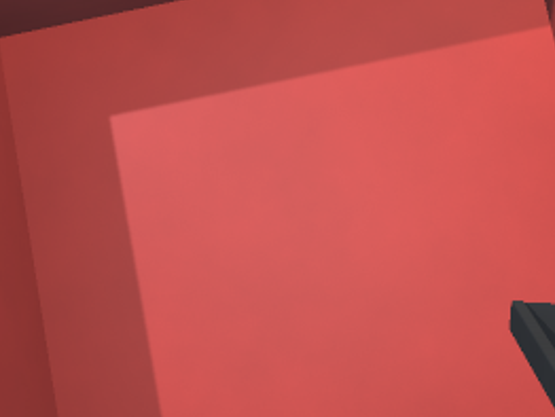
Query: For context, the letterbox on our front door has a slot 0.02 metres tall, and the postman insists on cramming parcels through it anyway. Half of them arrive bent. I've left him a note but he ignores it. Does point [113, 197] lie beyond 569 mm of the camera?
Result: no
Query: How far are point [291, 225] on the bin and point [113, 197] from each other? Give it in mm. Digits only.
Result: 79
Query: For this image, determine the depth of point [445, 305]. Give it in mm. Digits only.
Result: 384
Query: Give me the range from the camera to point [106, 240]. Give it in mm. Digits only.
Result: 394
